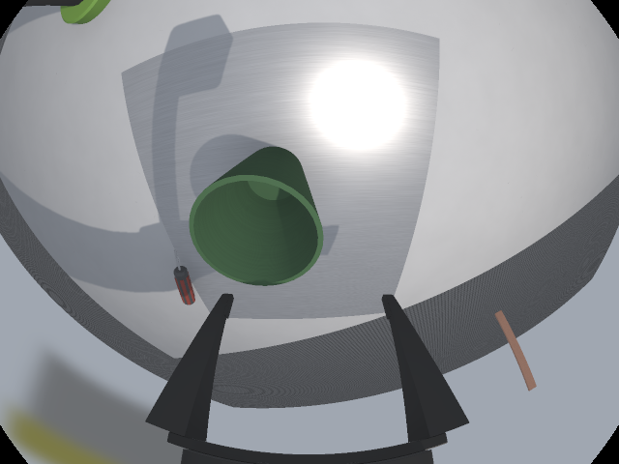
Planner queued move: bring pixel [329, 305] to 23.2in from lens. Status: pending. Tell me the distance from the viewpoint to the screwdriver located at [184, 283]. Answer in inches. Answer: The z-distance from the camera to the screwdriver located at [184, 283] is 10.3in.
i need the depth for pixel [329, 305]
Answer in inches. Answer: Measured from the camera, pixel [329, 305] is 12.5in away.
